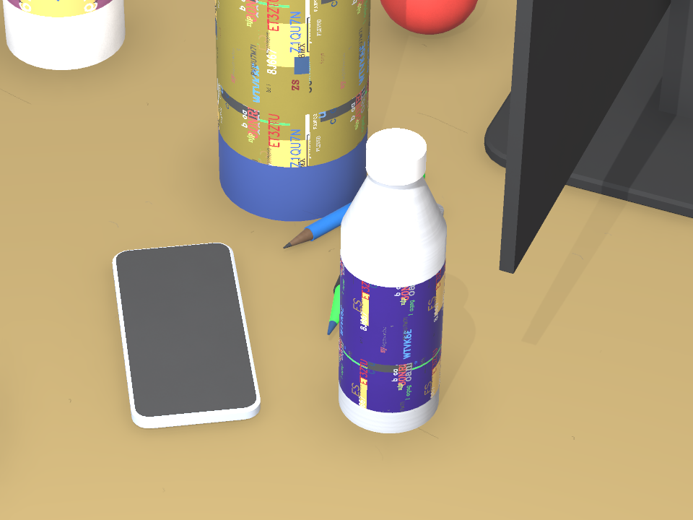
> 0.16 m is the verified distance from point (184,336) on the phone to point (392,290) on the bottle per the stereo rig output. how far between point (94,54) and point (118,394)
0.31 m
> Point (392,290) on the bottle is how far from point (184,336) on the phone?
0.16 m
